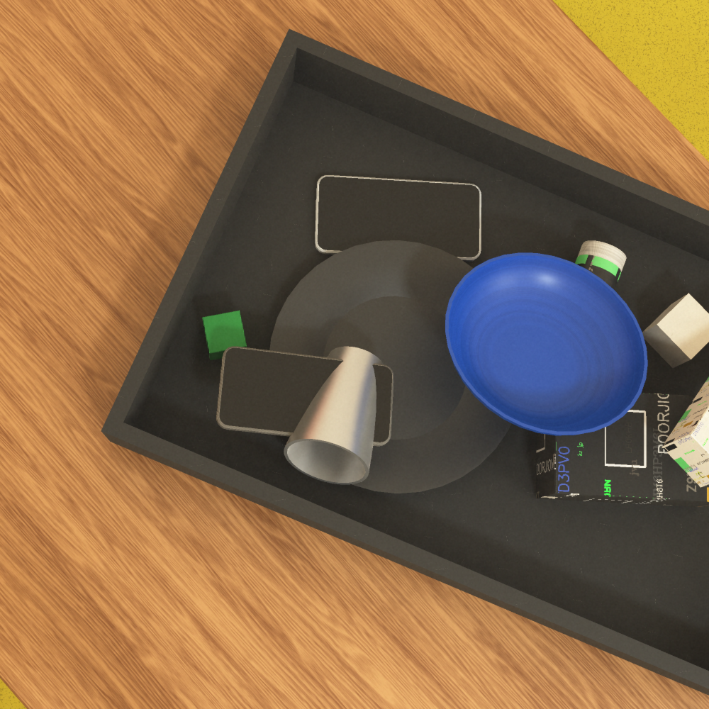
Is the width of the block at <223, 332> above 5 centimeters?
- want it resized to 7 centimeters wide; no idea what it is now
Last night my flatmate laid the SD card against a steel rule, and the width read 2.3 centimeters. no
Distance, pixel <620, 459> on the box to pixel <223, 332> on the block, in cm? 37
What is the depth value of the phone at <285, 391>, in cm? 99
